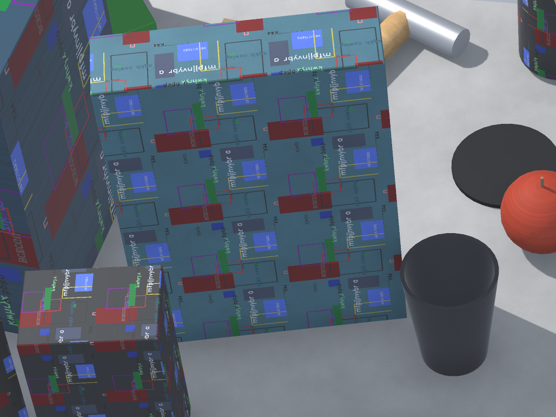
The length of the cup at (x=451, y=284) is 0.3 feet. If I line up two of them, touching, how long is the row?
0.6 feet.
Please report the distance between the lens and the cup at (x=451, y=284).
About 5.2 feet.
